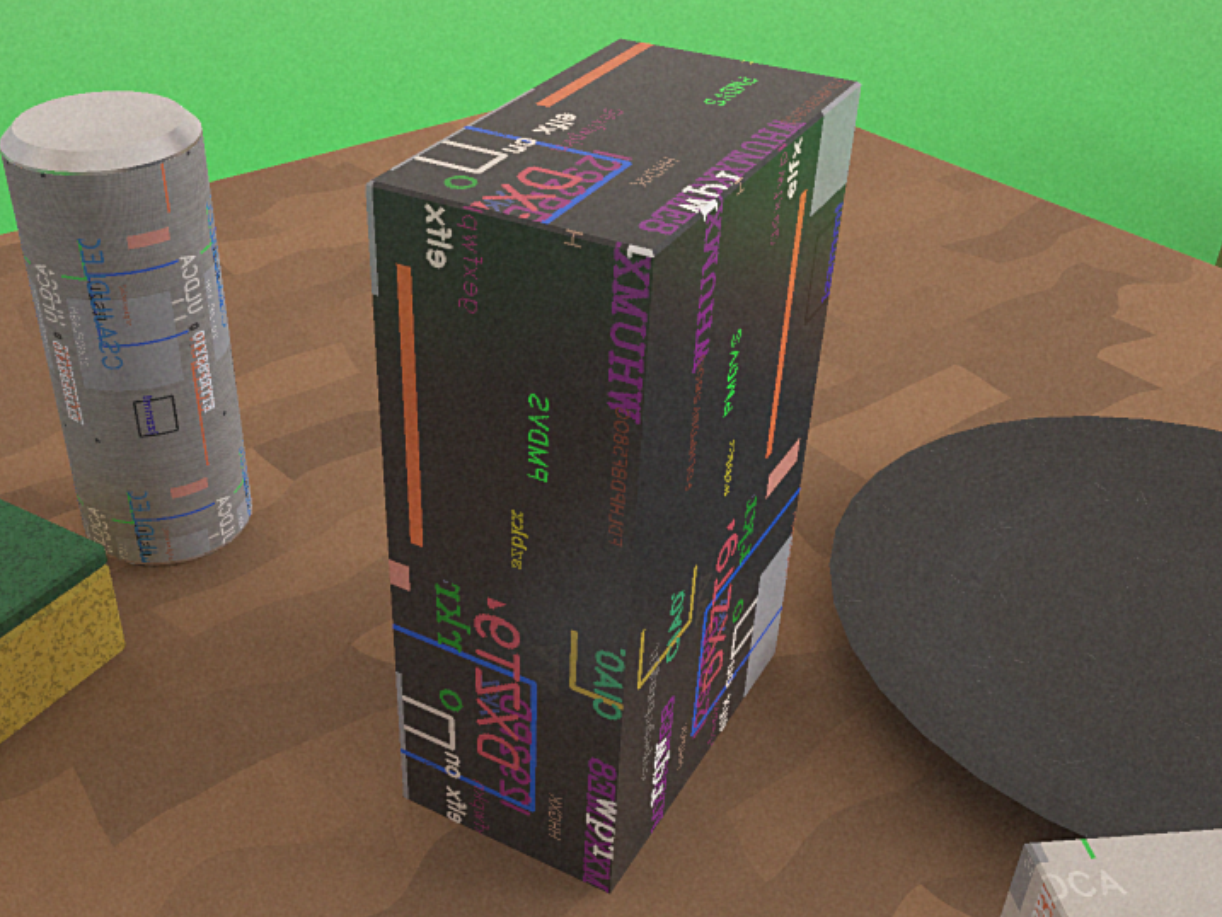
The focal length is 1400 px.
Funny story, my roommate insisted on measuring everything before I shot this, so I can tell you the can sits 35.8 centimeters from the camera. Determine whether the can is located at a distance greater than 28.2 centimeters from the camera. Yes
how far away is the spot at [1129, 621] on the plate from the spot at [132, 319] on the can About 28 centimeters
